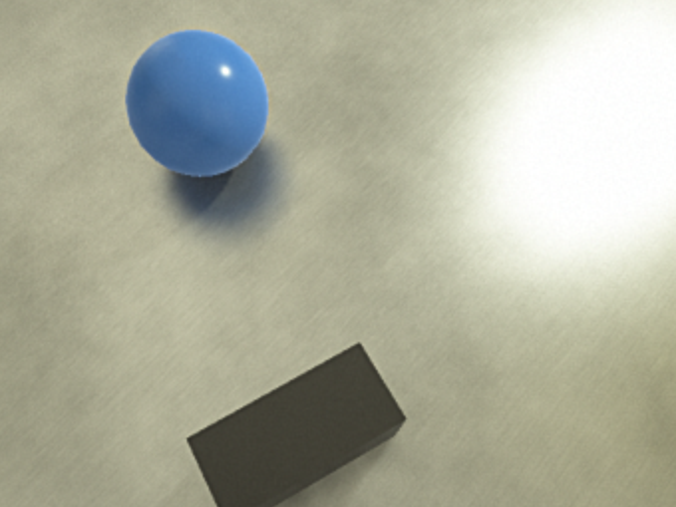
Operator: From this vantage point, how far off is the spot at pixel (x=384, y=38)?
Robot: approximately 325 millimeters
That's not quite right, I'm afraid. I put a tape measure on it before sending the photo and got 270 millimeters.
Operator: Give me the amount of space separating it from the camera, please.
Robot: 270 millimeters
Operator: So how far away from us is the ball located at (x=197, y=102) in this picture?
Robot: approximately 199 millimeters
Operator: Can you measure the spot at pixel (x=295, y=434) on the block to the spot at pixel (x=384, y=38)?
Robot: approximately 181 millimeters
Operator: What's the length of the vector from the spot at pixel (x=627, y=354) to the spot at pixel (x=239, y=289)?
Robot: approximately 138 millimeters
